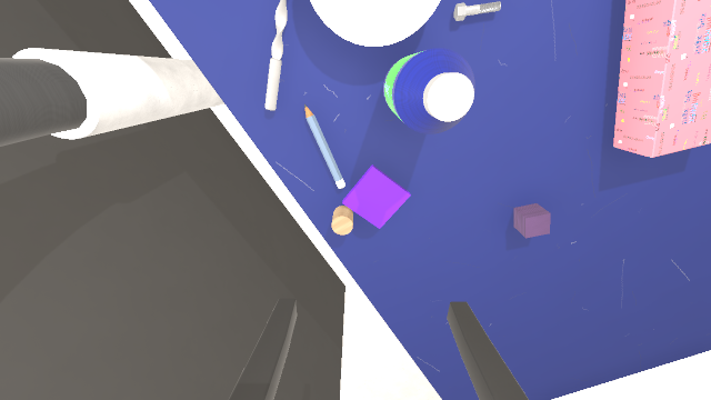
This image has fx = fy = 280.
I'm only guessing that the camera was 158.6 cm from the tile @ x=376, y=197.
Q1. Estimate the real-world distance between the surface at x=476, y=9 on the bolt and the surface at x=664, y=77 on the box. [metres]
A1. The distance from the surface at x=476, y=9 on the bolt to the surface at x=664, y=77 on the box is 0.182 m.

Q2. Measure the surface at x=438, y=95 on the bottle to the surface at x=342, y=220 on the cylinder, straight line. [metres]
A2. The surface at x=438, y=95 on the bottle and the surface at x=342, y=220 on the cylinder are 0.197 m apart.

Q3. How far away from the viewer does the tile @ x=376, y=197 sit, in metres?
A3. The tile @ x=376, y=197 is at a depth of 0.352 m.

